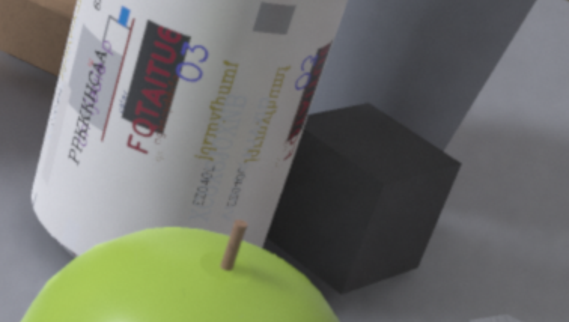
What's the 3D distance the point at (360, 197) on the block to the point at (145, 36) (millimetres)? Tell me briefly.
Approximately 88 mm.

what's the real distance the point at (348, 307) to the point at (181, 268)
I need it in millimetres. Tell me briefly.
Around 143 mm, point to point.

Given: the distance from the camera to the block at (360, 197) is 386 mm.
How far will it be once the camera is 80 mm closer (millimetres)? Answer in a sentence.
It works out to 306 mm.

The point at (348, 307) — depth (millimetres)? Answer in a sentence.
That's 391 mm.

